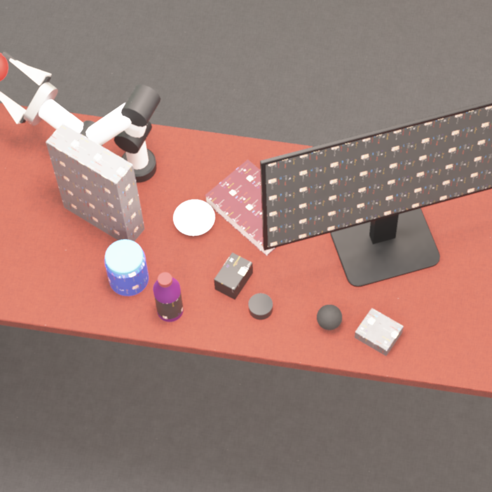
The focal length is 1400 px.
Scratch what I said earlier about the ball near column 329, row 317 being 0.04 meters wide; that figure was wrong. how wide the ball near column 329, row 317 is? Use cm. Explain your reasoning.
Depth ≈ 304.5 cm
Edges: (316, 317), (342, 317)
Span in the image = 342 - 316 = 26 px
True span = depth * span in the image / focal length = 304.5 * 26 / 1400 = 5.7 cm
